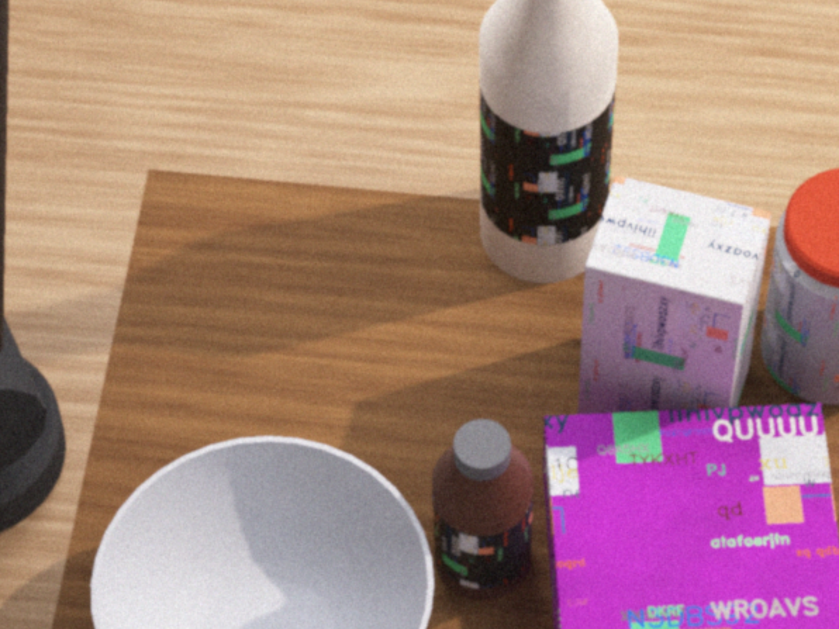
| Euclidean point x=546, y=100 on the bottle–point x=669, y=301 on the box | 13 centimetres. |
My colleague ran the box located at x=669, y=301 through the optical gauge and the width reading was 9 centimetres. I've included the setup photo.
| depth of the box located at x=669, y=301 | 153 centimetres. |
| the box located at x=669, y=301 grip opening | 9 centimetres. |
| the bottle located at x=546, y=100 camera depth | 155 centimetres. |
